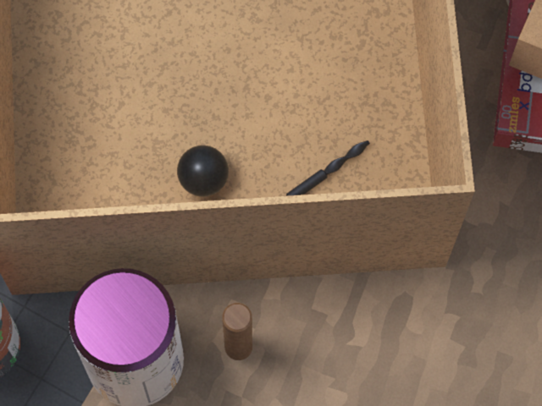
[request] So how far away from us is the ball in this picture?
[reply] 118.4 cm
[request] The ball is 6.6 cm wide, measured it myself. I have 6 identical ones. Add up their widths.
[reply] 39.6 cm
